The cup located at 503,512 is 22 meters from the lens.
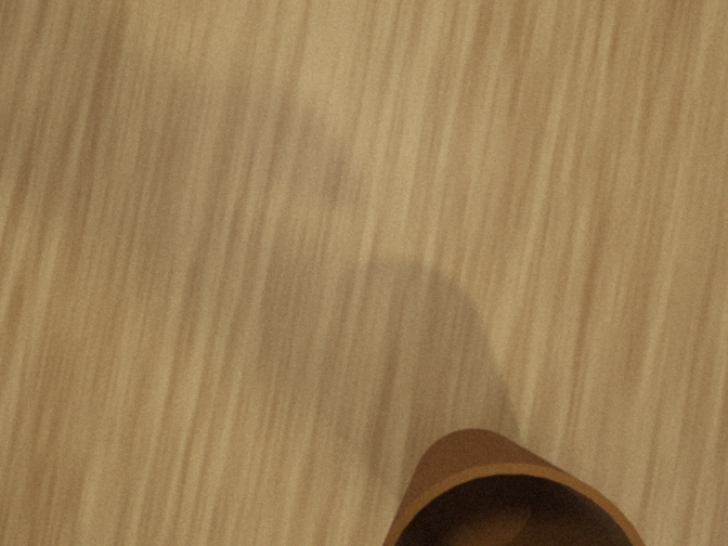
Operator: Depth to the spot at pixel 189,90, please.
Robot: 0.314 meters
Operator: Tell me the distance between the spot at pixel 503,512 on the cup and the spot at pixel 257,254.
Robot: 0.161 meters
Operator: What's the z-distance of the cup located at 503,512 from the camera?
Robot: I think there's been a mix-up: it looks like 0.291 meters, not 22 meters.
